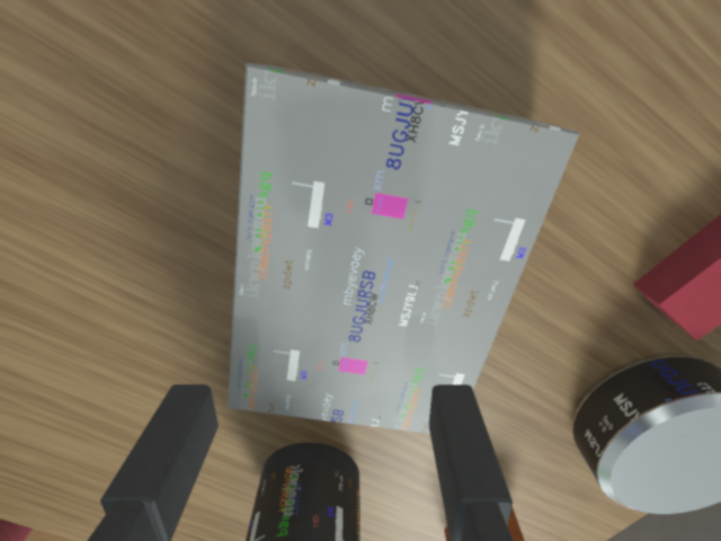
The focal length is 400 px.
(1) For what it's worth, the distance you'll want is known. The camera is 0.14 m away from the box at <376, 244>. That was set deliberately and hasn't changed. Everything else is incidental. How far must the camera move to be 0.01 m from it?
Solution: 0.13 m
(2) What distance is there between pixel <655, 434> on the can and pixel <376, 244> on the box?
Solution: 0.166 m
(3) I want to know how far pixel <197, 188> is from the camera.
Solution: 0.169 m
